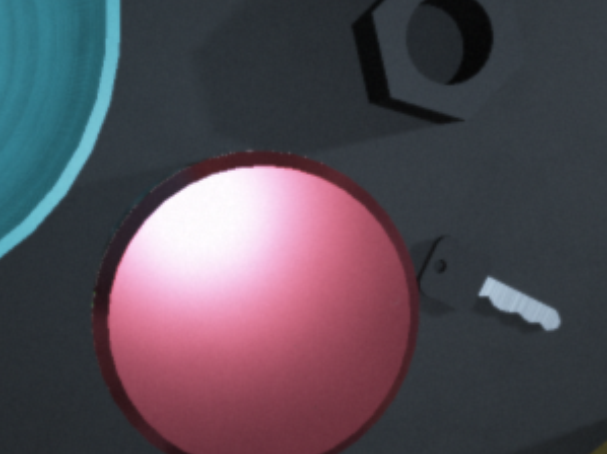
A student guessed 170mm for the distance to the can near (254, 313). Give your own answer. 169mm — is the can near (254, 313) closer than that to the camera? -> no
